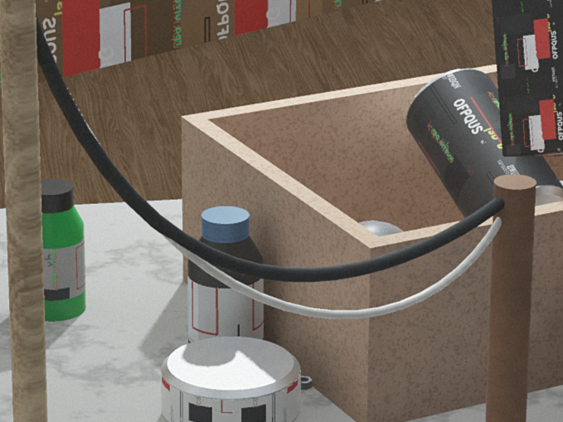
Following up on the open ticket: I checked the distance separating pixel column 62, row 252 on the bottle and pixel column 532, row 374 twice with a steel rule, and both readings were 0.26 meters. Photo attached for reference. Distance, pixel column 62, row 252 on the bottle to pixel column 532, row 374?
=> 0.26 meters
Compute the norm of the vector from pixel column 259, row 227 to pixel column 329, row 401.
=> about 0.1 meters
